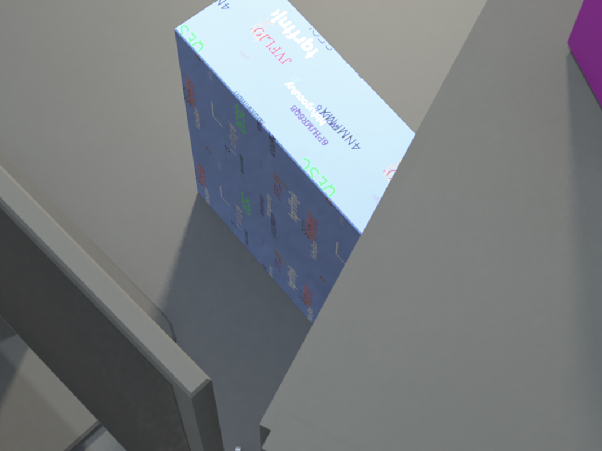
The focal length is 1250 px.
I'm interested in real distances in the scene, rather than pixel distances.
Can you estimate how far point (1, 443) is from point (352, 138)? 12.4 inches
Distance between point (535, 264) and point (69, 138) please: 23.8 inches
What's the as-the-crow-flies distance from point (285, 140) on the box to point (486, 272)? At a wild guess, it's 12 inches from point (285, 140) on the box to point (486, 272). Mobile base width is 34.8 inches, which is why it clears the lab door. 13.1 inches
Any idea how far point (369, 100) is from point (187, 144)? 10 inches
